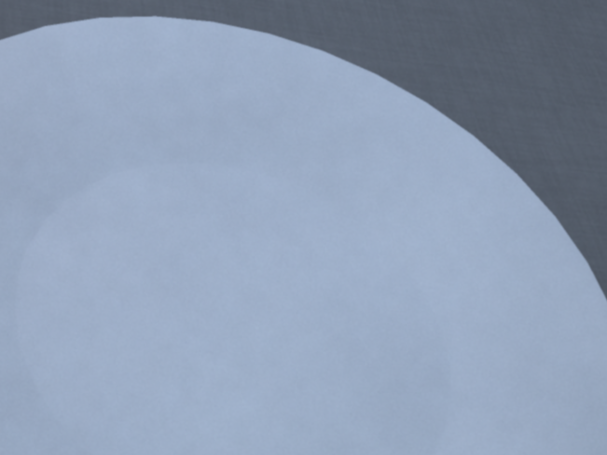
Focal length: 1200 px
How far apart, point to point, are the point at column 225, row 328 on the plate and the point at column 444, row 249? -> 7.3 cm.
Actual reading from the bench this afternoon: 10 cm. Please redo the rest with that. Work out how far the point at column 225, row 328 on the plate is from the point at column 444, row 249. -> 10 cm.
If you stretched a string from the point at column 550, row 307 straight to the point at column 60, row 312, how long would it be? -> 17.9 cm.
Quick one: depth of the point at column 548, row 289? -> 45 cm.
